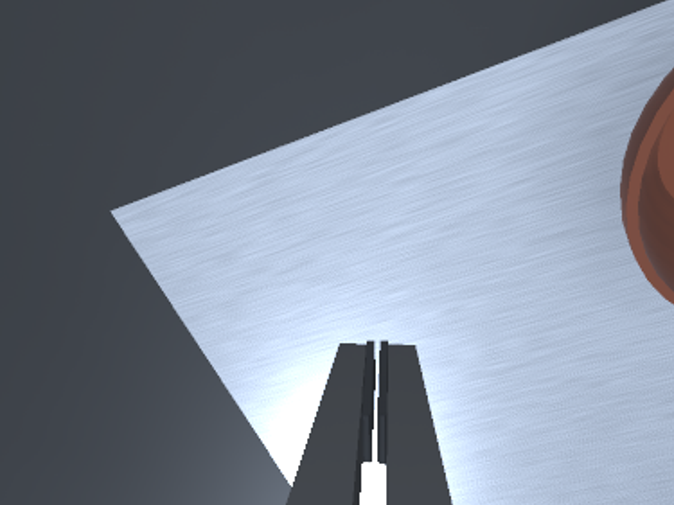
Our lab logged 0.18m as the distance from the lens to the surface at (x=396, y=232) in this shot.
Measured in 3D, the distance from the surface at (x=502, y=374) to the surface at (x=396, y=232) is 0.081m.
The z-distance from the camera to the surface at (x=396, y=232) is 0.18m.
